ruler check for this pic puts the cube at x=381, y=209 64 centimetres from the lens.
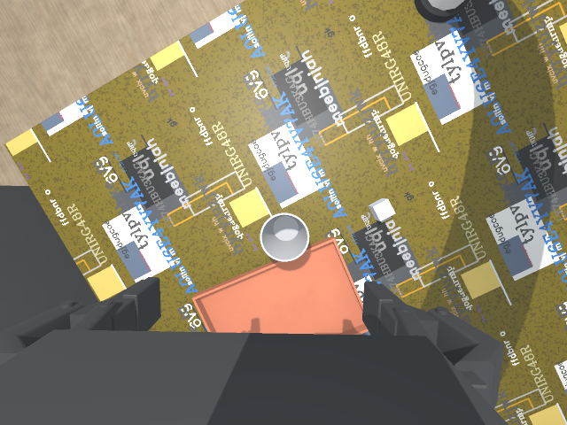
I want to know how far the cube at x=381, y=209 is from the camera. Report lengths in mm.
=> Using the given value, 640 millimeters.
